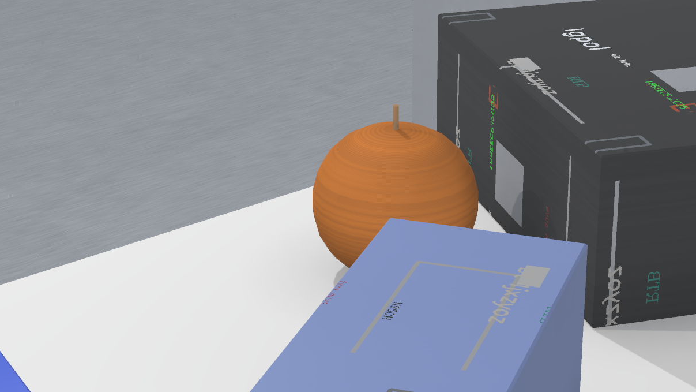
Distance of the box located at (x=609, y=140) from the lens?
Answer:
659 millimetres.
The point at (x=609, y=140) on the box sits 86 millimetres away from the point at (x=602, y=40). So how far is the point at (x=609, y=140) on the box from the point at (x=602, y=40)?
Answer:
86 millimetres.
